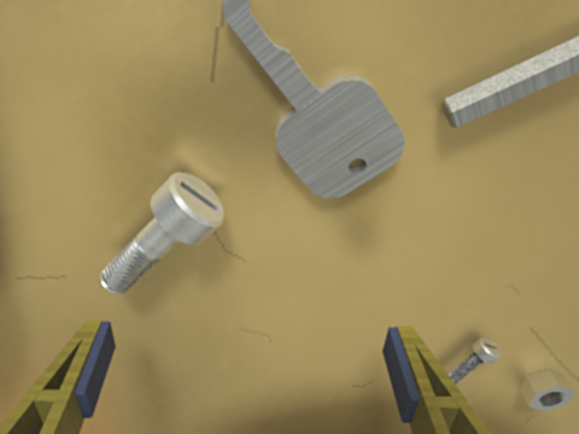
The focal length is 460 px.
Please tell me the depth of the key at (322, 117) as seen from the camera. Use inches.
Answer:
3.7
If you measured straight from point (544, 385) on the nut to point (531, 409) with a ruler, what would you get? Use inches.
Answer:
0.9
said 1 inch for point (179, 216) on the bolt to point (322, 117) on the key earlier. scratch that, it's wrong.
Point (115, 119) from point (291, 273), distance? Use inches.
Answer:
2.3
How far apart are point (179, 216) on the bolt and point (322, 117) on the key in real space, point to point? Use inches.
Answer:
1.4
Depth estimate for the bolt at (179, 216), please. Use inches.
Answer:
3.7
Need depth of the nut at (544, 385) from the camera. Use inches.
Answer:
6.1
